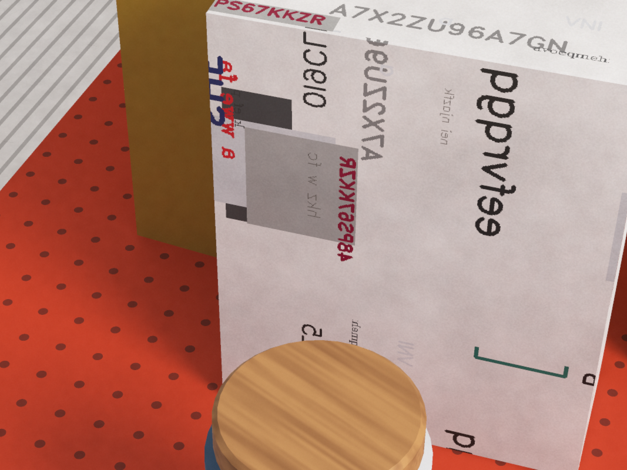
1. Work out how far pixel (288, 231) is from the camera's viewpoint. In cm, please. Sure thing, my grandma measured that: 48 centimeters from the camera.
48 centimeters
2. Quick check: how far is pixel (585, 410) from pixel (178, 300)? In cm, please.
Roughly 17.9 centimeters
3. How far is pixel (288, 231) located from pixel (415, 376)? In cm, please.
Roughly 7.2 centimeters
